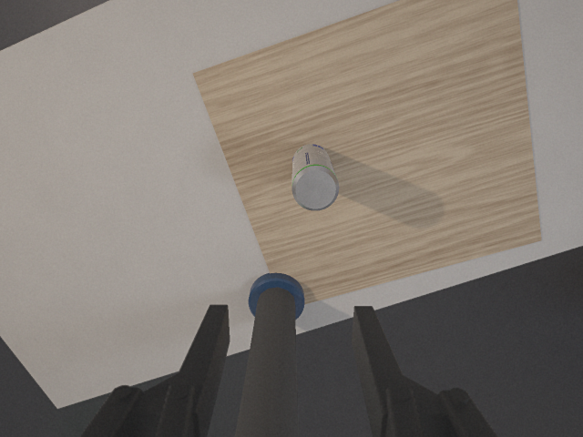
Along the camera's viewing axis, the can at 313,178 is 17 inches out.
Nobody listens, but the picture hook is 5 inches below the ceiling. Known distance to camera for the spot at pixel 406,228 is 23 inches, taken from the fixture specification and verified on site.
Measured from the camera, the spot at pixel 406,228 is 23 inches away.
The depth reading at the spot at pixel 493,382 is 61 inches.
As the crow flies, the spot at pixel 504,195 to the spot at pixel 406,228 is 6 inches.
